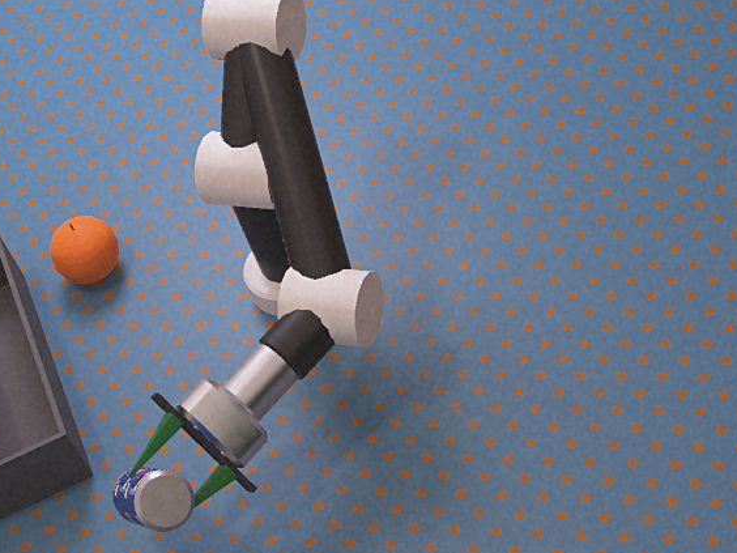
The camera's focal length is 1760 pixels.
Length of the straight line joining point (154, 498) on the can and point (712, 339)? Approximately 0.55 metres
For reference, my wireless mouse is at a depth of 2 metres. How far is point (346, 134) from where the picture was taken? Approximately 1.95 metres
